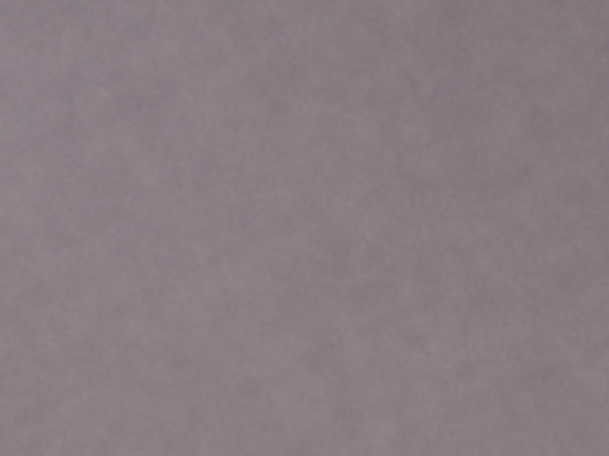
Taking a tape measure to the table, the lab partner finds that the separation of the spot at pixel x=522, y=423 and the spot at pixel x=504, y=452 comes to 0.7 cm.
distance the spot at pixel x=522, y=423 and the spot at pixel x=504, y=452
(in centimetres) 0.7 cm
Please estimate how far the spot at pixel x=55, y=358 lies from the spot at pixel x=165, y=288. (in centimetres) 2.6 cm
